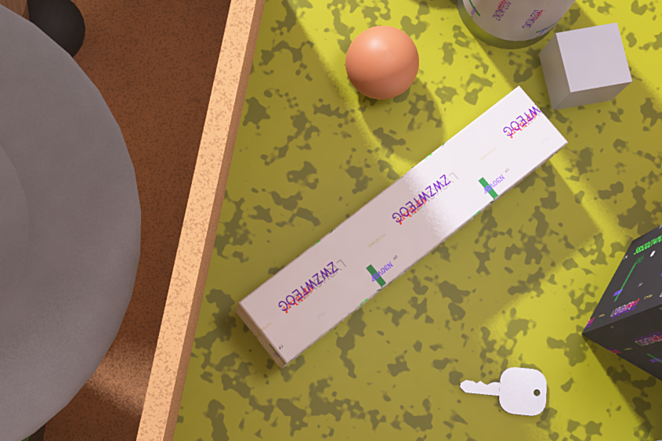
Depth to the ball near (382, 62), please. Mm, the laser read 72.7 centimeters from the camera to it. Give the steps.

Depth ≈ 72.7 cm (from the question)
So the depth is 72.7 cm.
